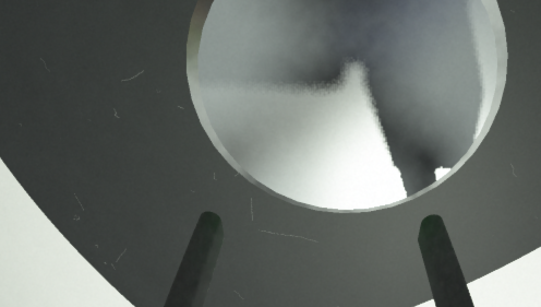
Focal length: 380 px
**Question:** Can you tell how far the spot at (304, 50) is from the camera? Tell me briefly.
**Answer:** The camera is 6.7 cm from the spot at (304, 50).

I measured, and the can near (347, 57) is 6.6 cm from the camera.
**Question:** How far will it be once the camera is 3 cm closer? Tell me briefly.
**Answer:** Going by the figure you gave, it's 3.6 cm.

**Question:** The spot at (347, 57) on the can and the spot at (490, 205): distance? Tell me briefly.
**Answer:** Straight line: 19.7 cm.

